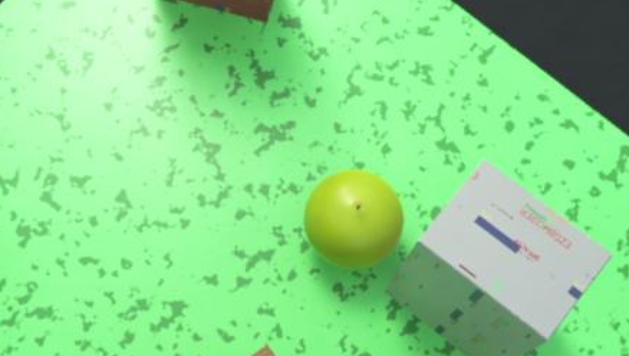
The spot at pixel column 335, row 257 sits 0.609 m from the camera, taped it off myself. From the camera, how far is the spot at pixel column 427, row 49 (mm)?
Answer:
678
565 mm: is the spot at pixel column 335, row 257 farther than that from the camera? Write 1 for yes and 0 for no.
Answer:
1
